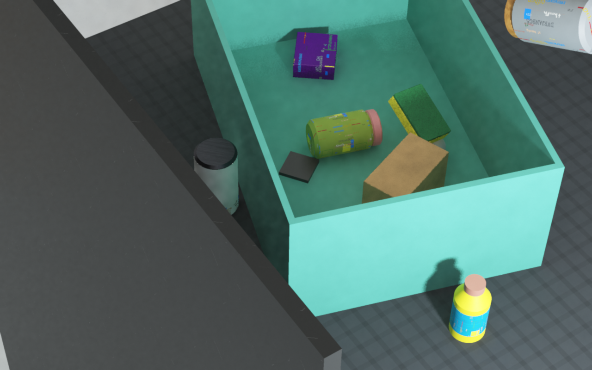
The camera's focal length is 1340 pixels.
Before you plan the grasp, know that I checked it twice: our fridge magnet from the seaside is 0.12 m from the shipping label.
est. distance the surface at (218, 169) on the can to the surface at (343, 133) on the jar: 0.24 m
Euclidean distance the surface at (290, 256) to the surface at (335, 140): 0.34 m
